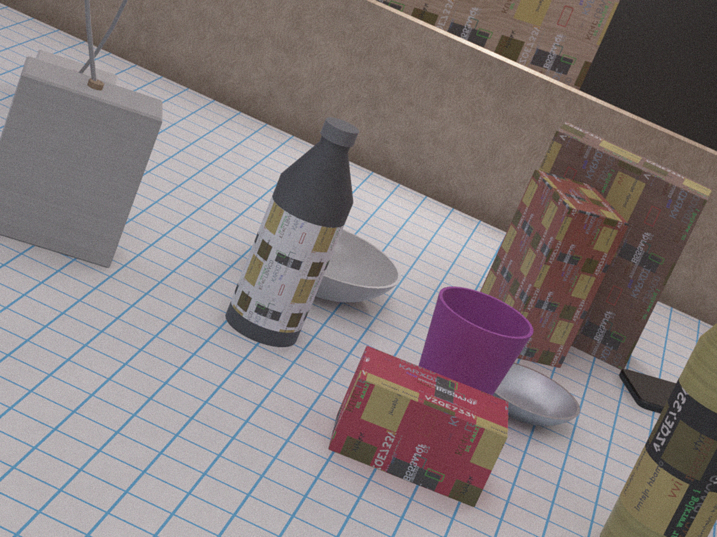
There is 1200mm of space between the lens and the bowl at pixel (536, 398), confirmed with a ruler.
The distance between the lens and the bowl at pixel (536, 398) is 1200mm.
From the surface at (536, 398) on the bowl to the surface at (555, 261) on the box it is 106mm.
